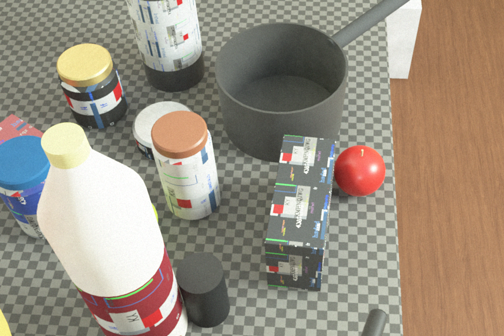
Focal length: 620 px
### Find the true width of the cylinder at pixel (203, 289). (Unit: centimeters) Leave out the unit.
4.6

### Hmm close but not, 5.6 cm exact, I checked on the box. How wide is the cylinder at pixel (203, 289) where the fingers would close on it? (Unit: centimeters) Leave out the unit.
5.6

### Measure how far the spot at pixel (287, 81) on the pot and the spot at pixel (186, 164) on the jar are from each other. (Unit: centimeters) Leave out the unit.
35

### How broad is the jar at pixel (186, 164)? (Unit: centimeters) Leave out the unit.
7.8

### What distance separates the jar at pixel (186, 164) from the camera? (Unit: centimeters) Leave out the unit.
82.6

